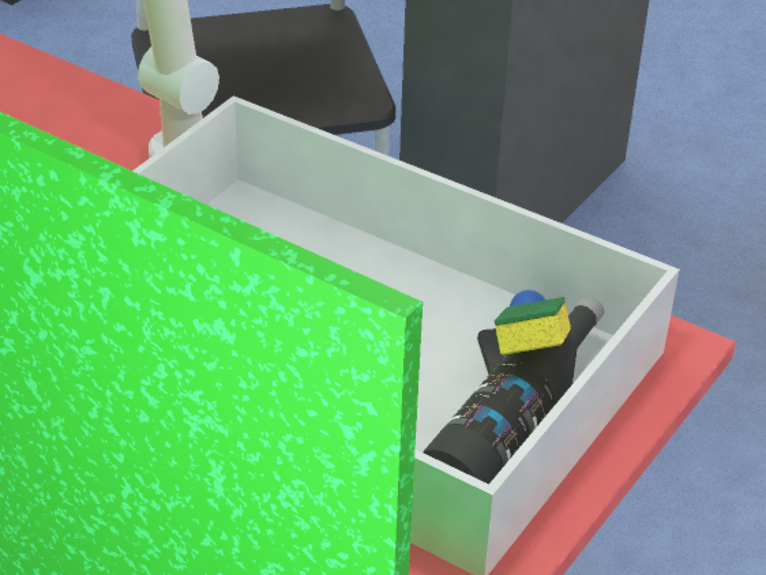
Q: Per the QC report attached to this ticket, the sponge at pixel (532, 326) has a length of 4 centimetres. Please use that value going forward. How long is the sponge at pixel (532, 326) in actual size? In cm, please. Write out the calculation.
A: Physical size ≈ 4.0 cm (given)
So the length is 4.0 cm.
